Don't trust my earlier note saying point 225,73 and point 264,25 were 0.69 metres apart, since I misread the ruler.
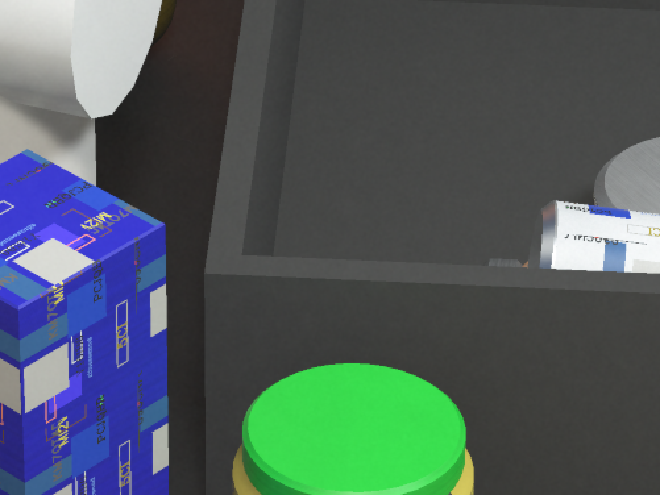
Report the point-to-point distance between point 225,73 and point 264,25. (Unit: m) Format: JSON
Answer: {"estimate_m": 0.2}
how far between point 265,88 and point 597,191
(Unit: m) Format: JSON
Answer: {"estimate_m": 0.17}
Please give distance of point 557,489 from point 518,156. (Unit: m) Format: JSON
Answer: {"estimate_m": 0.26}
